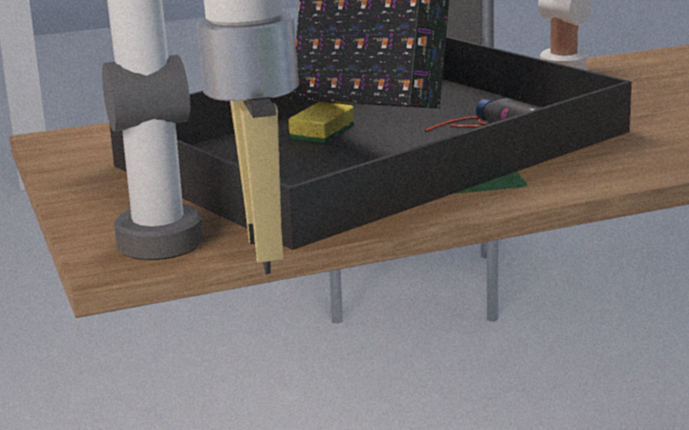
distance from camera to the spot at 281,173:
1710 mm
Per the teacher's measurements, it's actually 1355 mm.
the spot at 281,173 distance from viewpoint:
1355 mm
